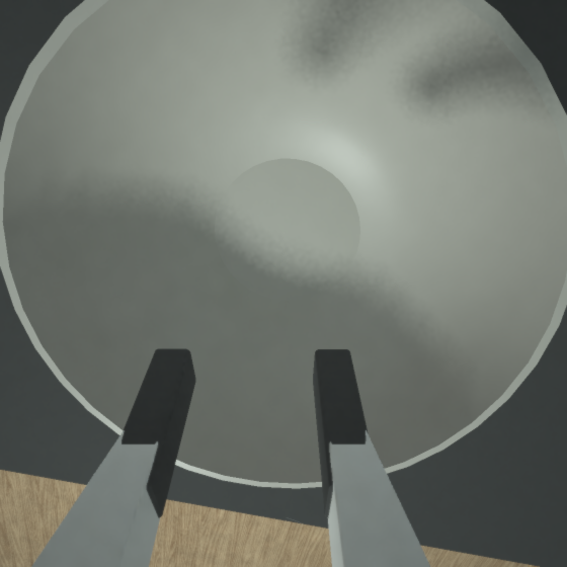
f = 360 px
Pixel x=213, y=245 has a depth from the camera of 18.2 centimetres.
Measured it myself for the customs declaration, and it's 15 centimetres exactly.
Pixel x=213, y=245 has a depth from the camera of 15 centimetres.
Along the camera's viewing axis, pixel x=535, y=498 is 20.5 centimetres out.
